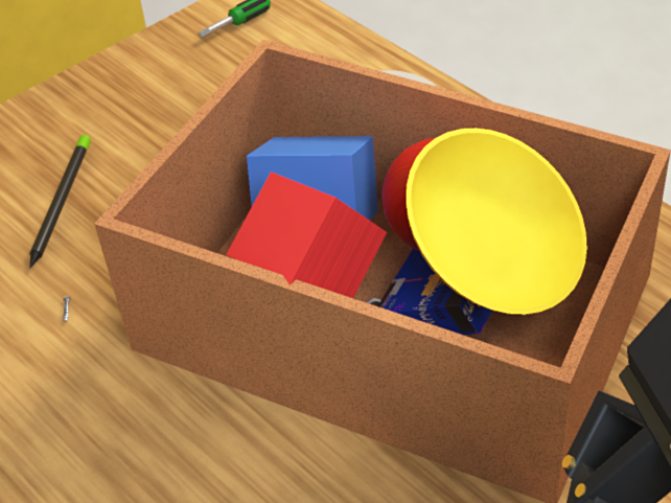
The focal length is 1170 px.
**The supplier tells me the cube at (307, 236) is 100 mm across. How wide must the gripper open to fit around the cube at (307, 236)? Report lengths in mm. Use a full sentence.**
The cube at (307, 236) has a width of 100 mm.

